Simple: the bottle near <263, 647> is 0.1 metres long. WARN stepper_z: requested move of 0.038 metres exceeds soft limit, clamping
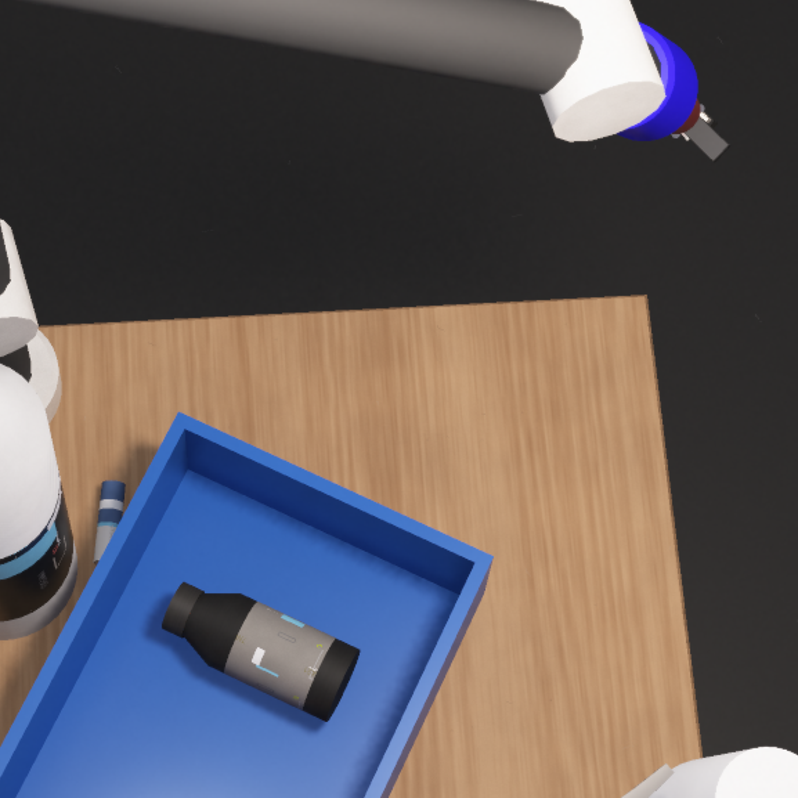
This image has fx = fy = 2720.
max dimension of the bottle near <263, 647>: 0.1 metres
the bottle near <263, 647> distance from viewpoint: 1.4 metres
